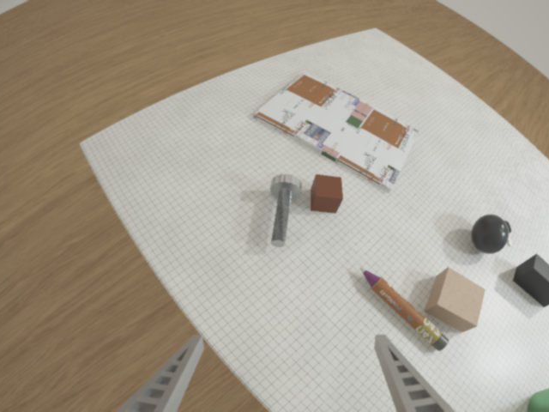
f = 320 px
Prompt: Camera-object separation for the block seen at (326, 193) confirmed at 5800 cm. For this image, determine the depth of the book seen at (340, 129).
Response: Depth: 47.3 cm.

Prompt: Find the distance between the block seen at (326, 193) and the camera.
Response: About 37.3 cm, going by the photo. Is 5800 cm a typo?

